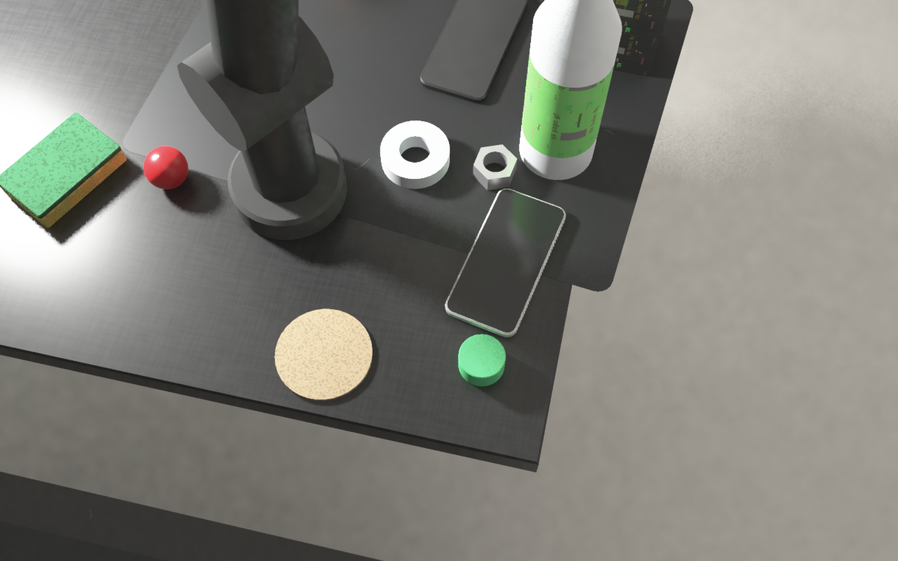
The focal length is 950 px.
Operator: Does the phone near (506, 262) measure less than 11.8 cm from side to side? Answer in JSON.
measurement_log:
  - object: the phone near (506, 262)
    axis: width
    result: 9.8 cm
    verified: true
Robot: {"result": true}
